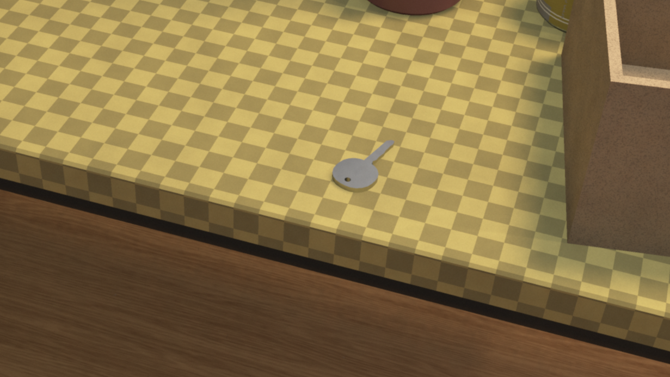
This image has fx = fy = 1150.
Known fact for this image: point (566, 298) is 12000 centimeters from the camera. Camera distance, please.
Roughly 66.1 centimeters. The 12000 centimeters figure must have the wrong number or unit.
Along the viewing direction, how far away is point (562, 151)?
That's 75.1 centimeters.
